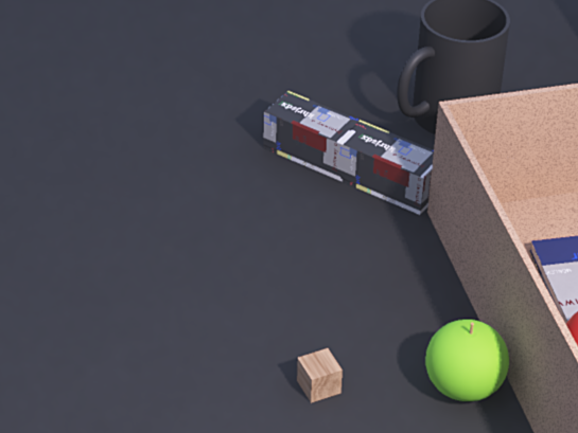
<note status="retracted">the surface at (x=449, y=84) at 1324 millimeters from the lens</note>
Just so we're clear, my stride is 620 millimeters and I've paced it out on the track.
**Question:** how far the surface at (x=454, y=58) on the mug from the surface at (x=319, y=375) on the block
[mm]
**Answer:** 359

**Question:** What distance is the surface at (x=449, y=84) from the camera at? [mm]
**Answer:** 1432

